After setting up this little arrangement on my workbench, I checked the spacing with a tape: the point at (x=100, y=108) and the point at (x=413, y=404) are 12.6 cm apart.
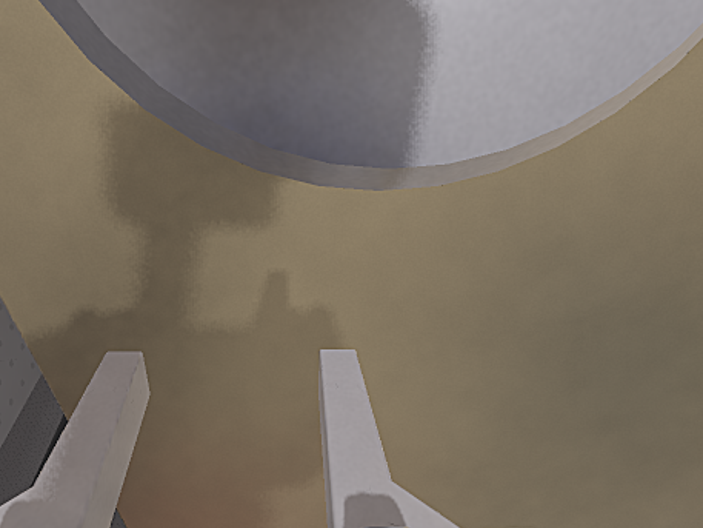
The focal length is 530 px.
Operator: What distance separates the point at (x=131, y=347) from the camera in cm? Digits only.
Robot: 14.9
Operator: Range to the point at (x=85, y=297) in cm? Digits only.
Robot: 13.8
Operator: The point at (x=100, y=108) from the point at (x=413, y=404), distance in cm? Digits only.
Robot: 12.6
